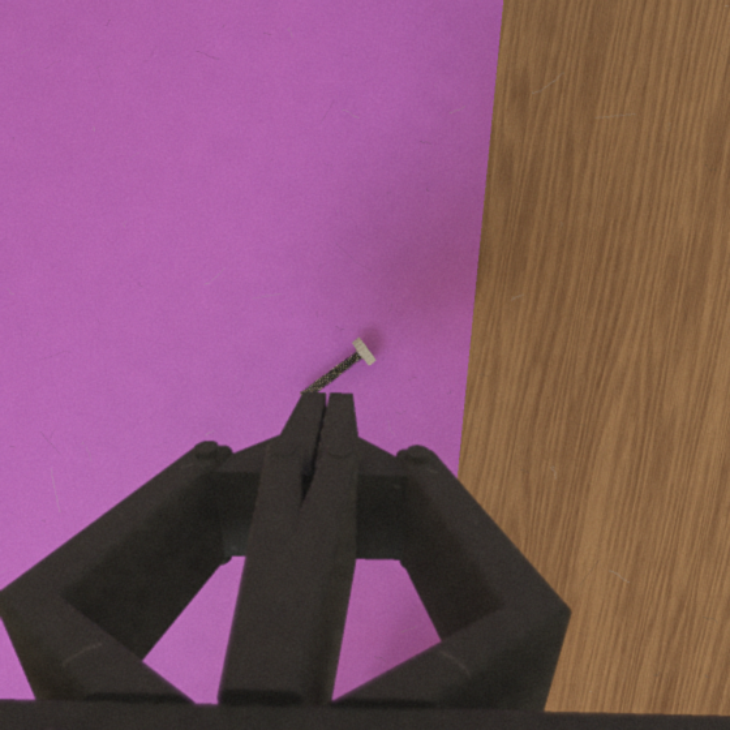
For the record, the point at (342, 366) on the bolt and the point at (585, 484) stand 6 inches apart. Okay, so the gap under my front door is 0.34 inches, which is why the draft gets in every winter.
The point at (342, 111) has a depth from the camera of 9 inches.
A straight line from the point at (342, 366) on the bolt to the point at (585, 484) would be 6 inches long.
